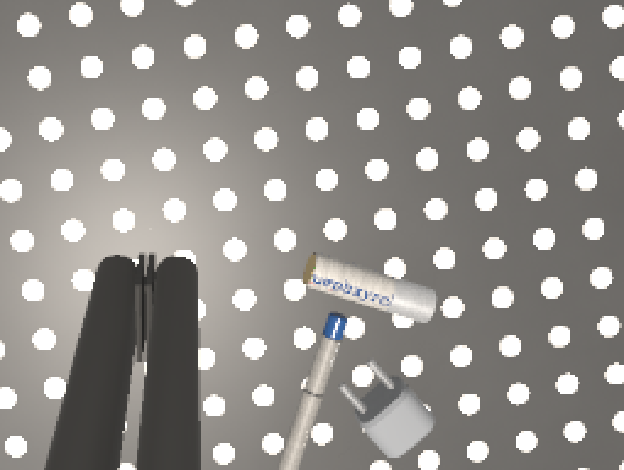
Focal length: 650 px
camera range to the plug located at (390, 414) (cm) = 35.1
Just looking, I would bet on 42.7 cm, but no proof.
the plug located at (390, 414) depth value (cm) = 35.1
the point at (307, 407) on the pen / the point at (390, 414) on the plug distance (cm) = 4.2
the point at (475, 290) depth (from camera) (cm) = 37.6
